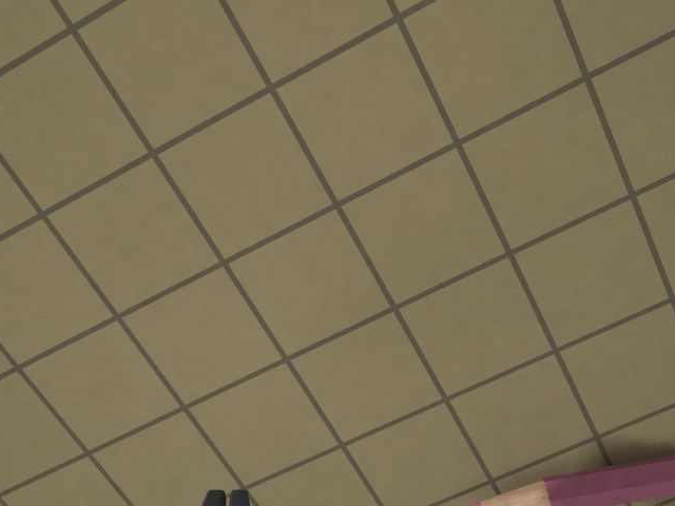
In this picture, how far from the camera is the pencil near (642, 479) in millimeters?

142mm.

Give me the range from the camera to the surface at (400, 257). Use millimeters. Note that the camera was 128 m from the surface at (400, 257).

Roughly 128mm. The 128 m figure must have the wrong number or unit.

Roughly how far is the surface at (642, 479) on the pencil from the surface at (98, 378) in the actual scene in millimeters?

The distance is about 106mm.

